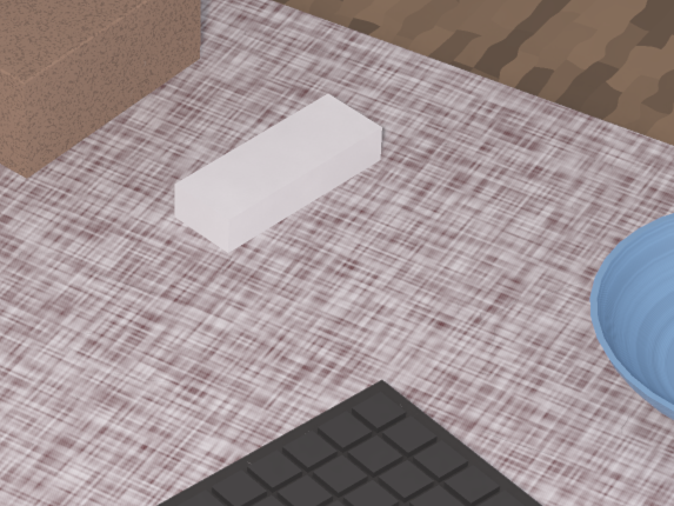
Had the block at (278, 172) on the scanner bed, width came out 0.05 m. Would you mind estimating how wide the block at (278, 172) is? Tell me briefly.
0.05 m
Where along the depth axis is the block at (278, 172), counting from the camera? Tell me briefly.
2.05 m from the camera.
